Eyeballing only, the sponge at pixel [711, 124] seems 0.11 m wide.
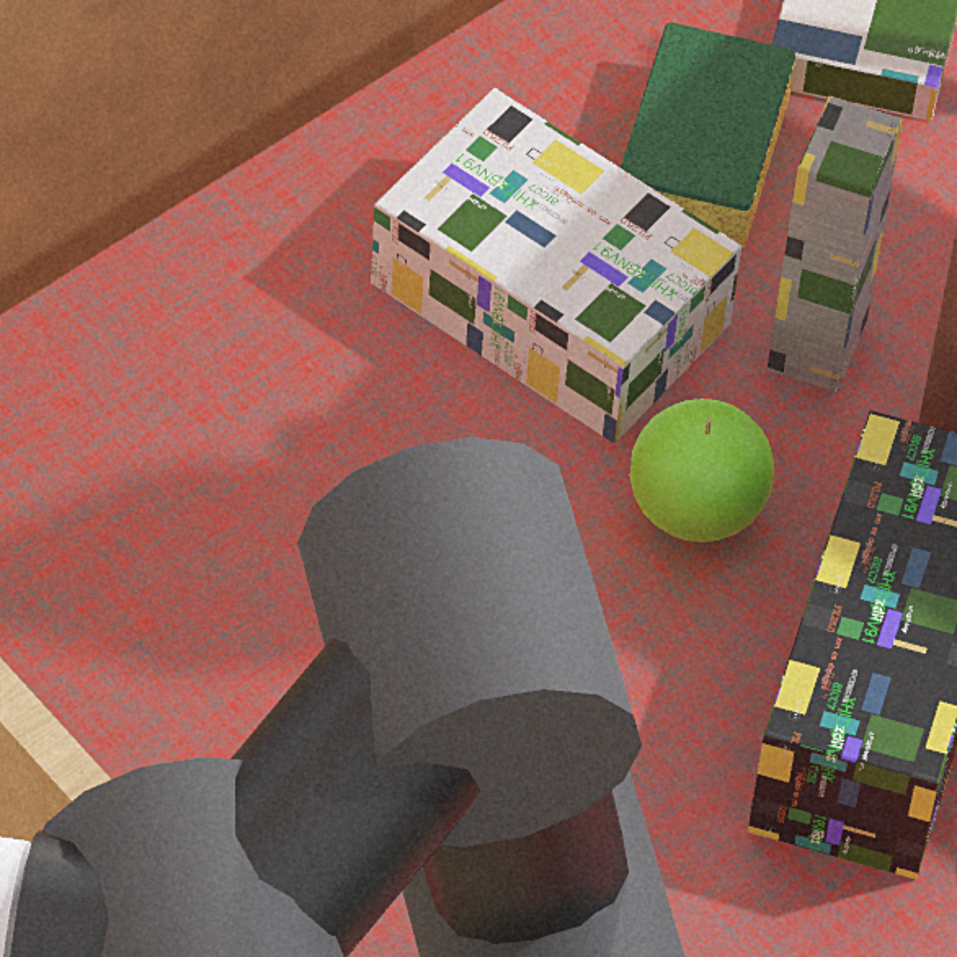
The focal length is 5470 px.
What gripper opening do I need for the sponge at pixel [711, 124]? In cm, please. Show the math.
Depth ≈ 274.5 cm
Edge pixels: (638, 111), (773, 151)
Apparent span = √((773 − 638)² + (151 − 111)²) = 141 px
Actual span = depth × apparent span / focal length = 274.5 × 141 / 5470 = 7.1 cm
